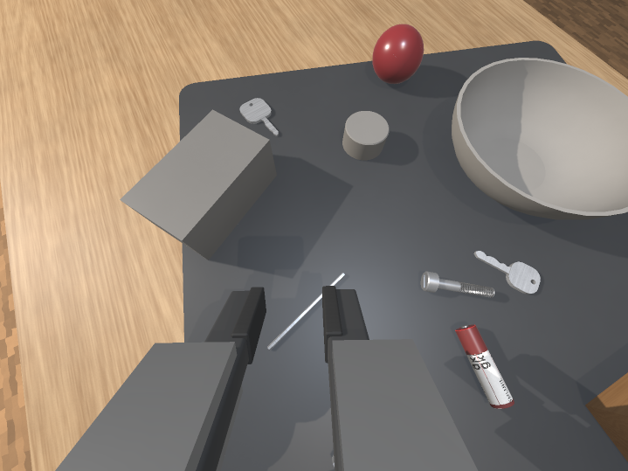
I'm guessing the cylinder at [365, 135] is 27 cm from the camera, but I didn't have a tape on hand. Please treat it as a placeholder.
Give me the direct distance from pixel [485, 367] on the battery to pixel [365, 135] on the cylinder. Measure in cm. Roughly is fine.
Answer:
20
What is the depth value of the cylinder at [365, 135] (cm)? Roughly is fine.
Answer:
23
